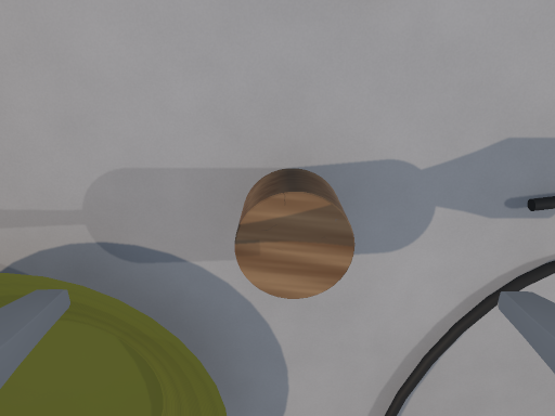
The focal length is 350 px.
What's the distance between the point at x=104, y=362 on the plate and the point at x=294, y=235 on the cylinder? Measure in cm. about 11.8 cm
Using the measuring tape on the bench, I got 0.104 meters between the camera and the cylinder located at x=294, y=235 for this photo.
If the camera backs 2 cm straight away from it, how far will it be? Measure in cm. 12.4 cm
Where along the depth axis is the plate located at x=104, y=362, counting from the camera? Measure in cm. about 15.1 cm
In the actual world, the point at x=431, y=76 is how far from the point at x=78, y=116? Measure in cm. about 11.7 cm
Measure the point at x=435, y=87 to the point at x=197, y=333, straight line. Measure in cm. about 13 cm
